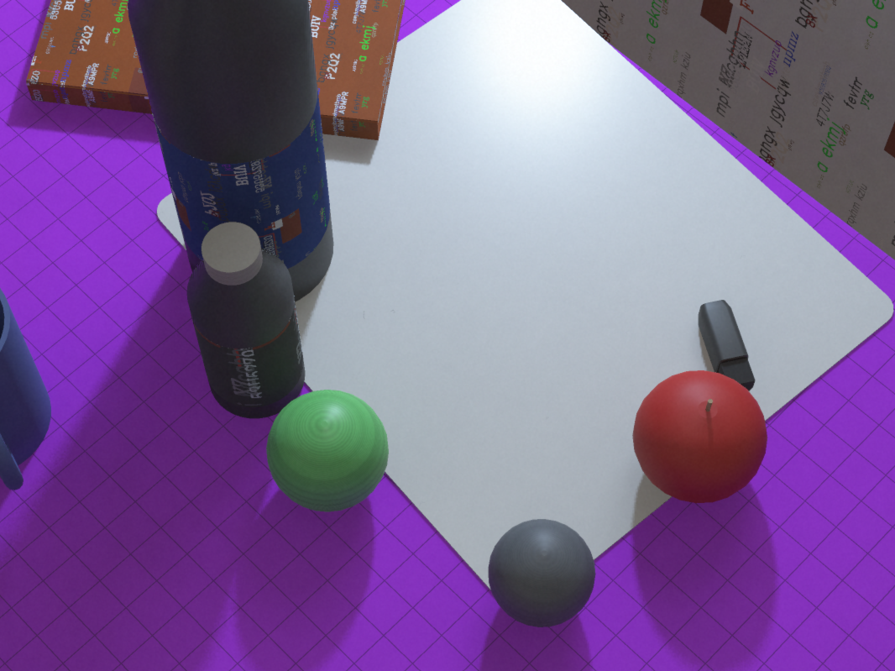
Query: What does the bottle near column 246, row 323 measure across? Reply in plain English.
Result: 5.4 cm or so.
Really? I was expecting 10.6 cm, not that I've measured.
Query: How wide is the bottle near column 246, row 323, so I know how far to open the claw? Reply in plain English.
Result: Just about 5.4 cm.
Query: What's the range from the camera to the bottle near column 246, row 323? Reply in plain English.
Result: Somewhere near 91.5 cm.
